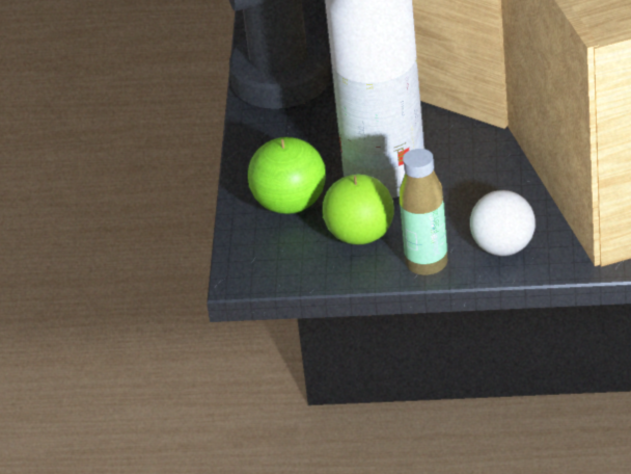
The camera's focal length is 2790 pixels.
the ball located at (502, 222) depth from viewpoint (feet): 9.3
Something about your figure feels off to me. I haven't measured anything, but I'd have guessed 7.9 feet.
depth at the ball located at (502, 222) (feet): 9.3
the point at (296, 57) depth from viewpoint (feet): 10.1
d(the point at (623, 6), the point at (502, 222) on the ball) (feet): 0.9
